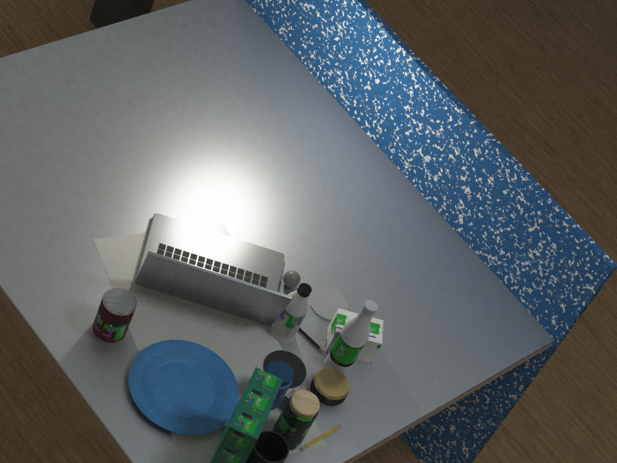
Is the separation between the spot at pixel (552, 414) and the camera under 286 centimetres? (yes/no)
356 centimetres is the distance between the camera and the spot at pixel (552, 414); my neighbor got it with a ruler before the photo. No
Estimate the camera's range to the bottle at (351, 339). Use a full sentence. The bottle at (351, 339) has a depth from the camera of 262 centimetres.
